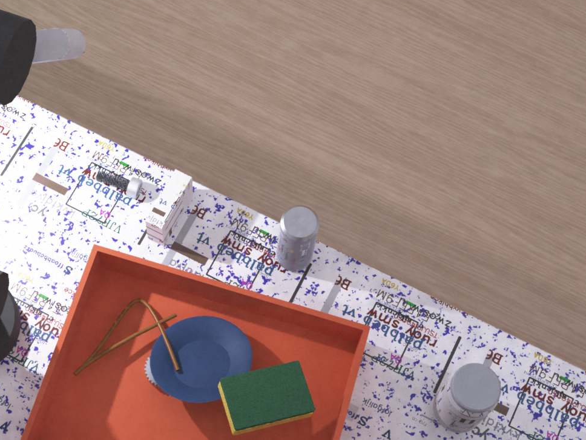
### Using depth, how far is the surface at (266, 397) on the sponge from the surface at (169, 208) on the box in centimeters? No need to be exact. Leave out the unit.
30

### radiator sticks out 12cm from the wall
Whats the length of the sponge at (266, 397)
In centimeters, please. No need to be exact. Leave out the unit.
12

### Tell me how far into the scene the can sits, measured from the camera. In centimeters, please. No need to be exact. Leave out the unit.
160

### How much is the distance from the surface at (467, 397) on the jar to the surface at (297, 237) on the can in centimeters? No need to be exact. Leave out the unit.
30

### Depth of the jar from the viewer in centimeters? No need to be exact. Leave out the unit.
152

